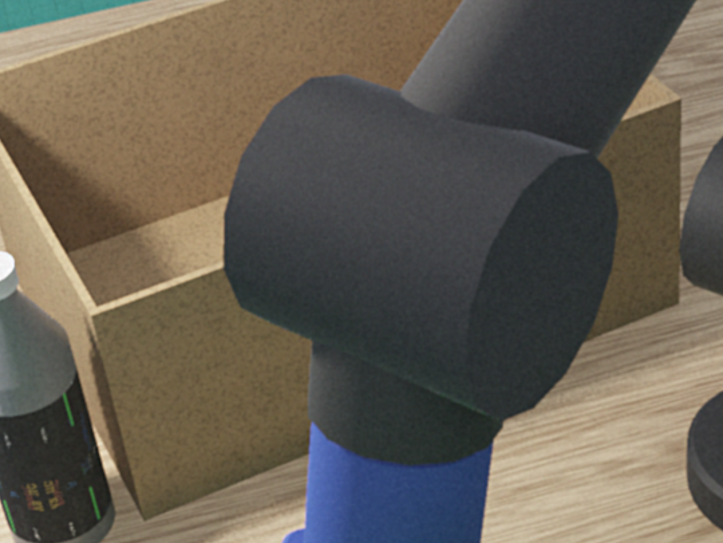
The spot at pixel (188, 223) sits 135.2 cm from the camera.
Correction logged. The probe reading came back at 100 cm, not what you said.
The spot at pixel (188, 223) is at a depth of 100 cm.
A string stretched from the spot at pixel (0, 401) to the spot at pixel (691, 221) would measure 29.9 cm.
